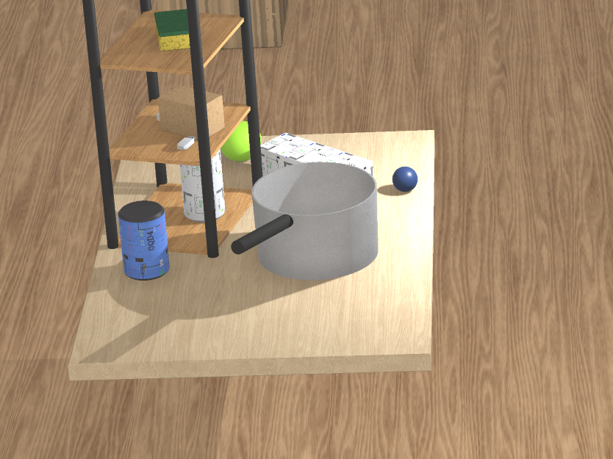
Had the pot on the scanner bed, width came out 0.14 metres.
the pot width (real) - 0.14 metres.
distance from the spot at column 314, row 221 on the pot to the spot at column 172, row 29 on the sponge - 0.28 metres.
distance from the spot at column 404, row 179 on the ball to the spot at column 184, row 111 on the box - 0.29 metres.
